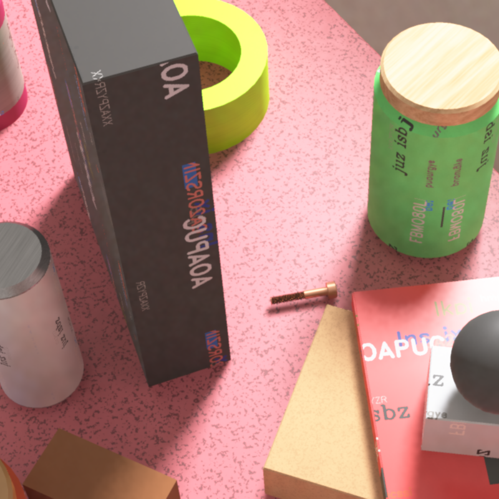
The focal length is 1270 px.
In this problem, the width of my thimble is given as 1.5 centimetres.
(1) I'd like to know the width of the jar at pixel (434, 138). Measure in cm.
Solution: 7.9 centimetres
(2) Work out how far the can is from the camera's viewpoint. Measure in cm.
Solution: 71 centimetres
